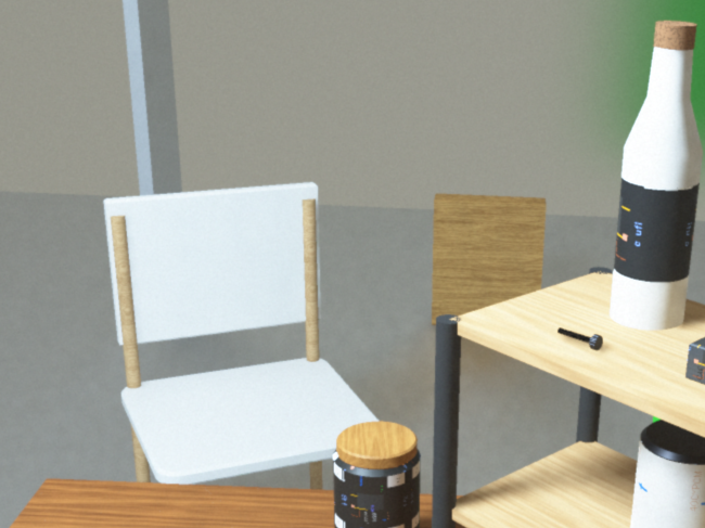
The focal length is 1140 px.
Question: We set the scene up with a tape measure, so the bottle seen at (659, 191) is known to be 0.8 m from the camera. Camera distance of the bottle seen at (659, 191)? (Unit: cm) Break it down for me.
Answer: Depth ≈ 80.0 cm (your figure)
No estimate is needed, so the answer is 80.0 cm.
